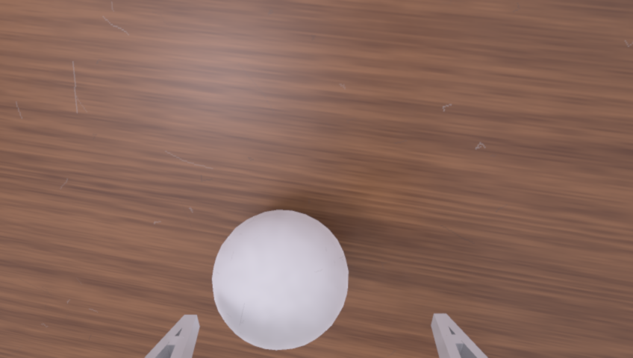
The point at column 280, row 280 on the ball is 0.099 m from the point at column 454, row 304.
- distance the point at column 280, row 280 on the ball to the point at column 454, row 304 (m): 0.099
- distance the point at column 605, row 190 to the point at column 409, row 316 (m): 0.103
